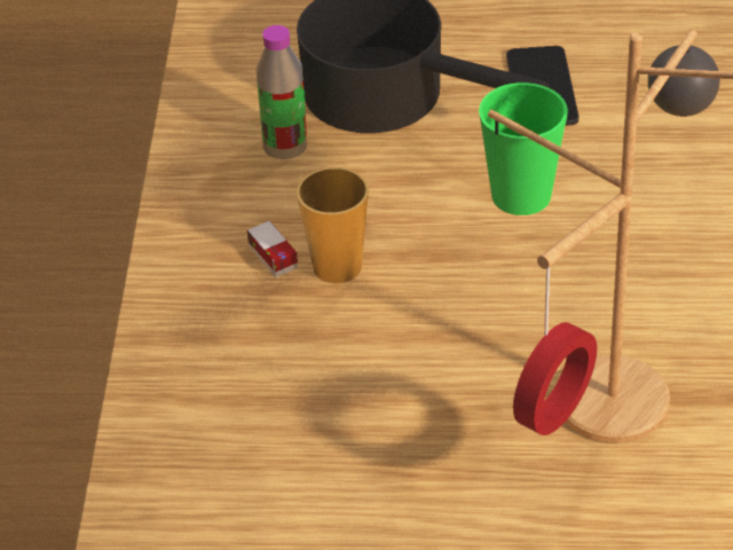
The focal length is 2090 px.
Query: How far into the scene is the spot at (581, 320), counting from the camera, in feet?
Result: 7.3 ft
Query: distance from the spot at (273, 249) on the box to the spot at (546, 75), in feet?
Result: 1.5 ft
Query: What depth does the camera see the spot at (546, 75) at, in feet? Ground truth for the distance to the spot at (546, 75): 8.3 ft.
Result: 8.3 ft
